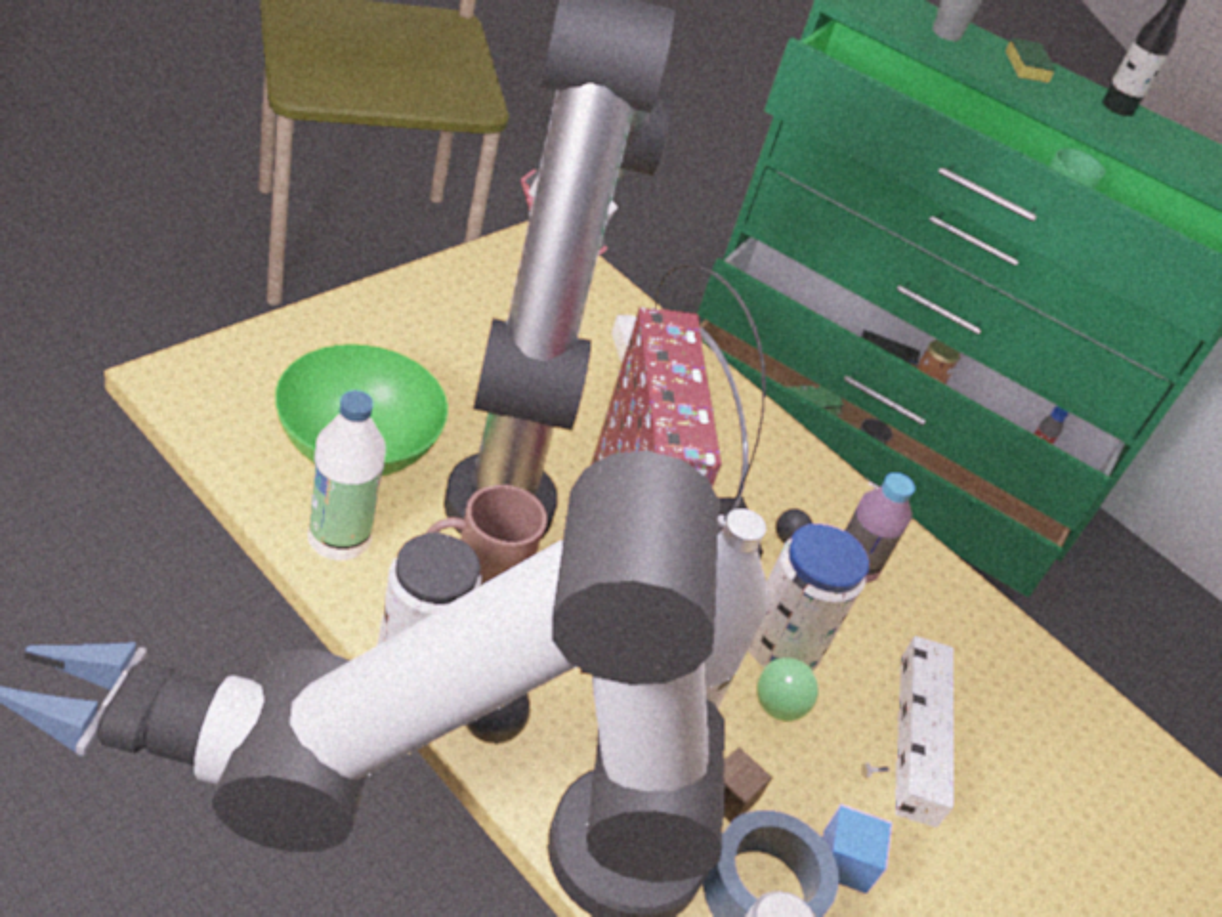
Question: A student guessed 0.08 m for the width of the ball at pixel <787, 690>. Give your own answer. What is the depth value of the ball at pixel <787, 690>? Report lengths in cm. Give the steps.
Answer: Actual size: about 5.8 cm
Opposite edges: (757, 690), (818, 690)
Size in the image = 818 - 757 = 61 px
Focal length: about 1330 px
Depth = focal length * actual size / size in the image = 1330 * 5.8 / 61 = 126.5 cm
